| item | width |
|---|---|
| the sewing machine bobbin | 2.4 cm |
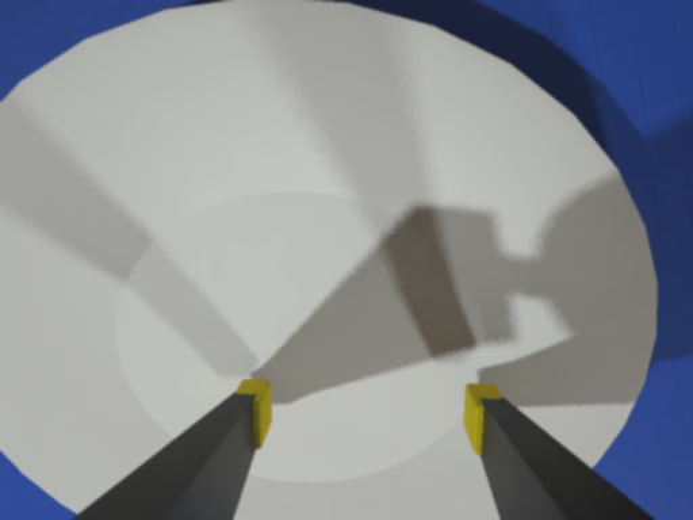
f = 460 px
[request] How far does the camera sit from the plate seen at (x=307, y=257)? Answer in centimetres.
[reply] 13.8 cm
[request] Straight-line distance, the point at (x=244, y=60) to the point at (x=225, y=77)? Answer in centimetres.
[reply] 0.6 cm
